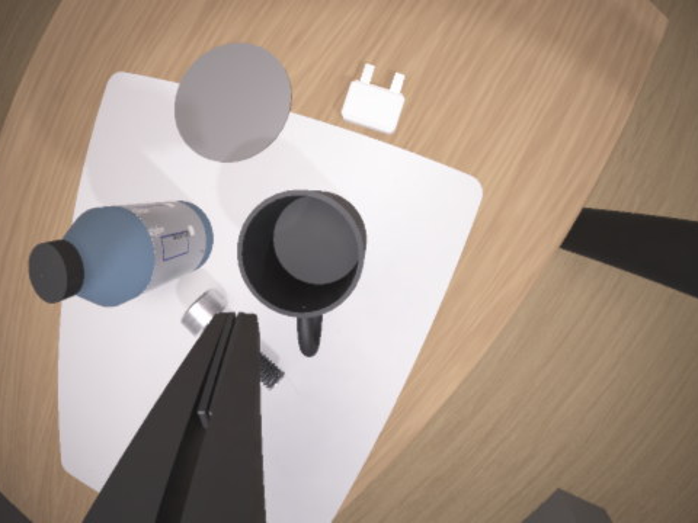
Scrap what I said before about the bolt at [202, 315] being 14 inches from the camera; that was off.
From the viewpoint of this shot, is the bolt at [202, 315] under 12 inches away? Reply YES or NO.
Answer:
YES
